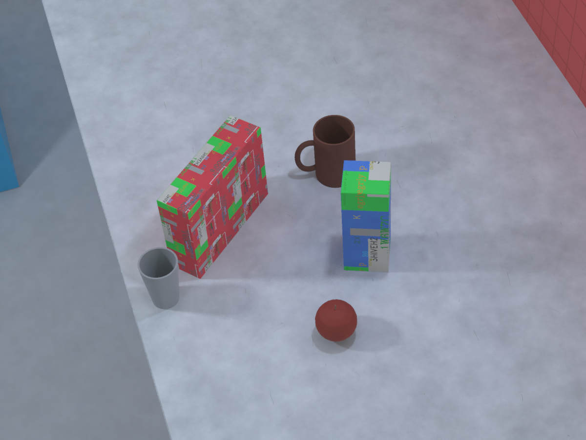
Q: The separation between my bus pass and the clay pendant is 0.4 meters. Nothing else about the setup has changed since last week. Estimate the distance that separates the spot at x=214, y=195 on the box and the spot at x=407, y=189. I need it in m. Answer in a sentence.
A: The segment joining the spot at x=214, y=195 on the box and the spot at x=407, y=189 has a length of 0.38 meters.
